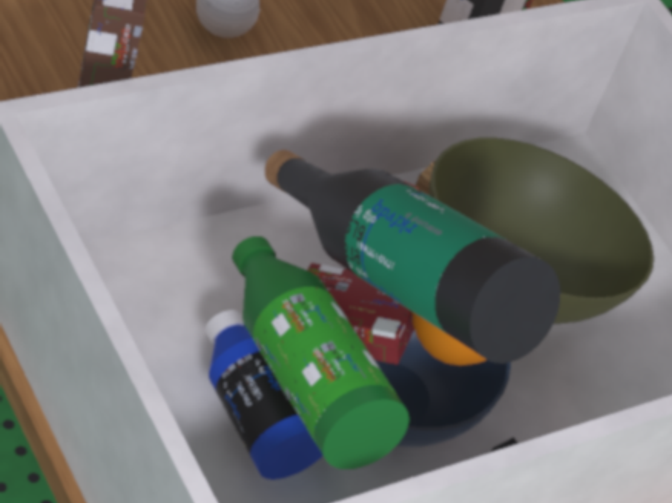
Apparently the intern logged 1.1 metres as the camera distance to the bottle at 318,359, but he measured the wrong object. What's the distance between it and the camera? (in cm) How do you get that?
Real size ≈ 6.2 cm
Edges: (273, 374), (349, 324)
Apparent size = √((349 - 273)² + (374 - 324)²) = 91 px
Focal length ≈ 1910 px
Depth = focal length · real size / apparent size = 1910 · 6.2 / 91 = 130.1 cm
